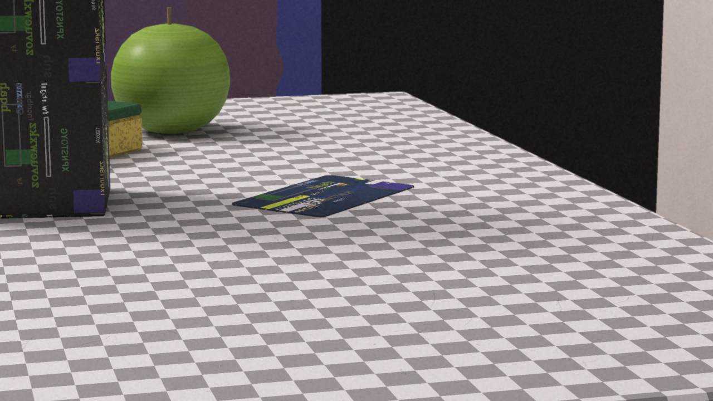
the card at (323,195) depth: 817 millimetres
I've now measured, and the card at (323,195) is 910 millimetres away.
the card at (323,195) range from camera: 910 millimetres
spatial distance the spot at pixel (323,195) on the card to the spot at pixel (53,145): 151 millimetres
